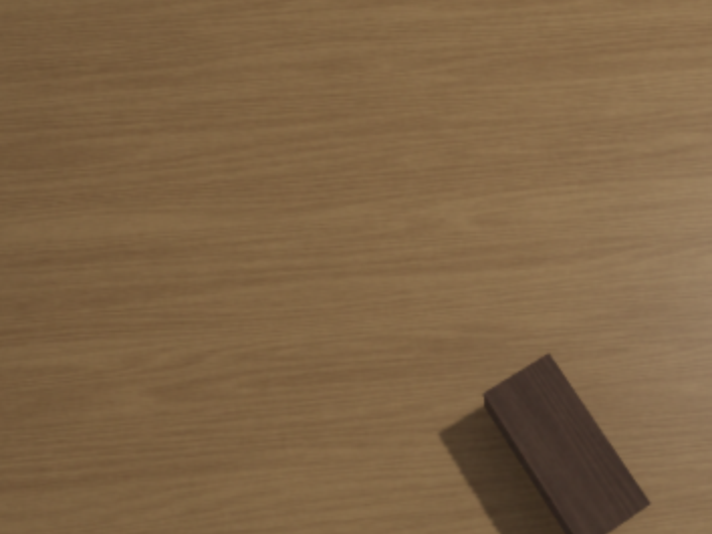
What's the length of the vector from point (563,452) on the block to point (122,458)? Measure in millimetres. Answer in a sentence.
In the real scene, point (563,452) on the block and point (122,458) are separated by 155mm, point to point.
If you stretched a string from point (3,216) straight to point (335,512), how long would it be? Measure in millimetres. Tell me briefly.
The distance from point (3,216) to point (335,512) is 176mm.
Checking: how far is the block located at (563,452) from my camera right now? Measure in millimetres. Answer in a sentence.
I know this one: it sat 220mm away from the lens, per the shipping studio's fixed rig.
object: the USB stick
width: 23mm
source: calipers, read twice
In camera coordinates, the block located at (563,452) has a depth of 220mm.
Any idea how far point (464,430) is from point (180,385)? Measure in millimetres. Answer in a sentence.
The vector from point (464,430) to point (180,385) has a length of 105mm.
